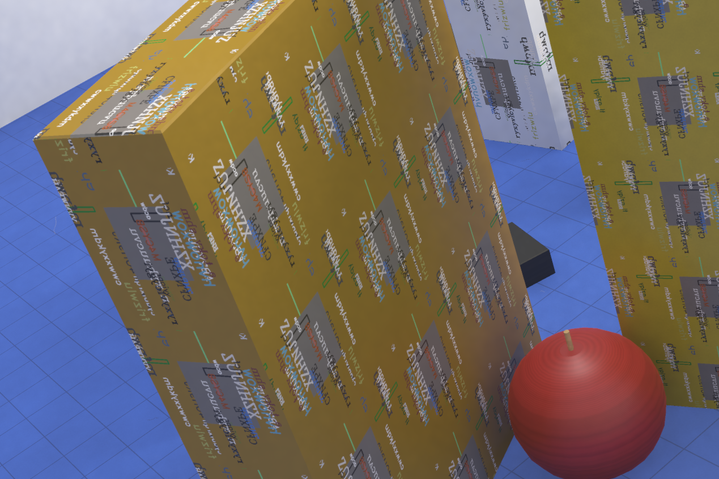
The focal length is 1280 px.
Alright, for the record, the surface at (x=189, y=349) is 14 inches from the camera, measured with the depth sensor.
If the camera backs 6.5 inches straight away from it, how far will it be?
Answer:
20.5 inches
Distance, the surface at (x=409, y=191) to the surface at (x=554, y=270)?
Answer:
Approximately 6.8 inches
